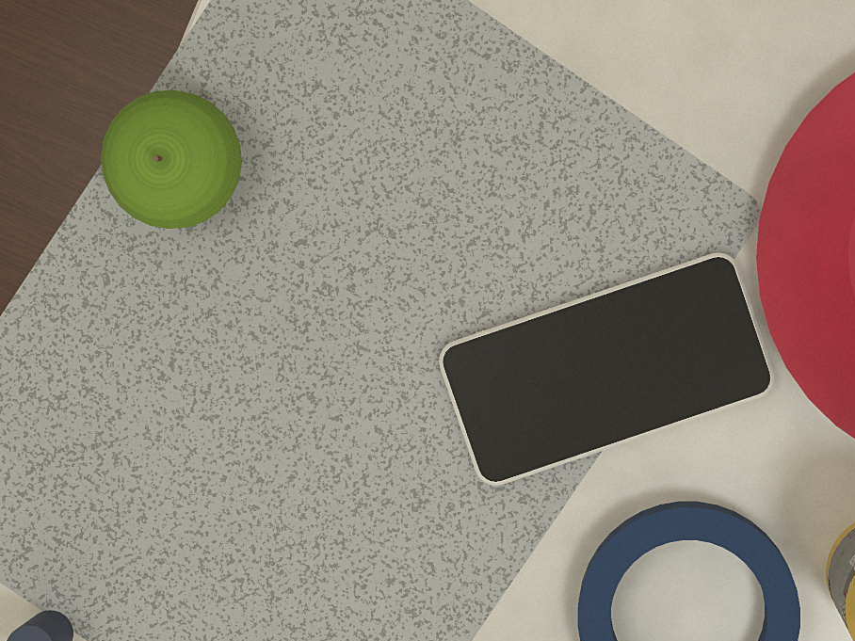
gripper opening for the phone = 7.3 centimetres
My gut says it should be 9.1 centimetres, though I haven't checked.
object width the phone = 7.3 centimetres
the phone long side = 15.3 centimetres
